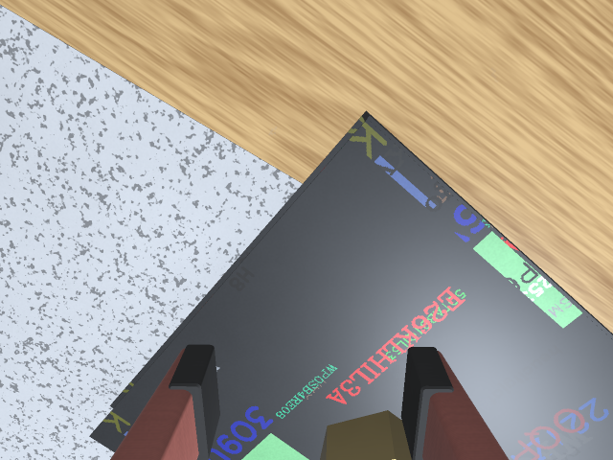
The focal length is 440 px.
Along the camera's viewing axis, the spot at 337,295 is 13.7 centimetres out.
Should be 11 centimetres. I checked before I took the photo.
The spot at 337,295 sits 11 centimetres from the camera.
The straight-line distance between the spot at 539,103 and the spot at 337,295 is 6.7 centimetres.
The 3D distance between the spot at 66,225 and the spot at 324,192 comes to 7.5 centimetres.
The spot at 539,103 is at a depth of 10.4 centimetres.
